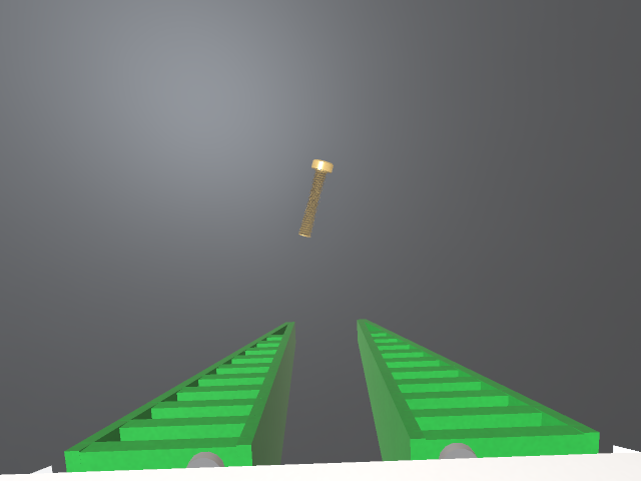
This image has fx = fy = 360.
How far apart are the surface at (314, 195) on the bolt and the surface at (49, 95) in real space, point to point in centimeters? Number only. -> 25.4
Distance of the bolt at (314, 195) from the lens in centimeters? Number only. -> 31.9
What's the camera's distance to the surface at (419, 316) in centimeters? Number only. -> 34.6
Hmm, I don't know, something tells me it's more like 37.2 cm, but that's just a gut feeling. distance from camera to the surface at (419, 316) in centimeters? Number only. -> 34.6
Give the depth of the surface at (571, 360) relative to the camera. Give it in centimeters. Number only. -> 35
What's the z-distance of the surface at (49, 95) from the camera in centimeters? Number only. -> 32.3
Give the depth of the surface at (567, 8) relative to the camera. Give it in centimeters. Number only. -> 31.4
